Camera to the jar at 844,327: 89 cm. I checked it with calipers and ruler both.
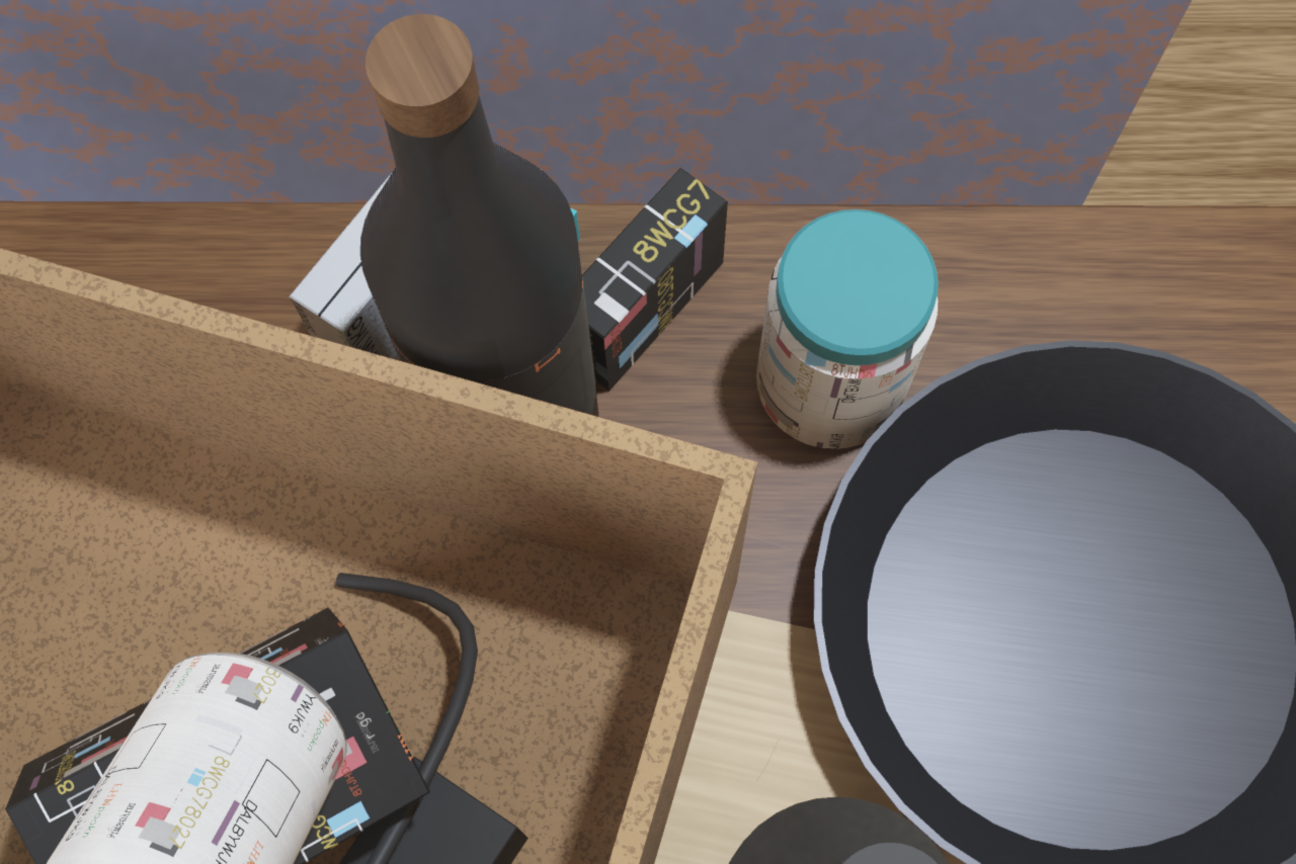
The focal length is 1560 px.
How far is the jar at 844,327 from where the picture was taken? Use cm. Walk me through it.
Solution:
Depth ≈ 89.0 cm (your figure)
Answer: 89.0 cm
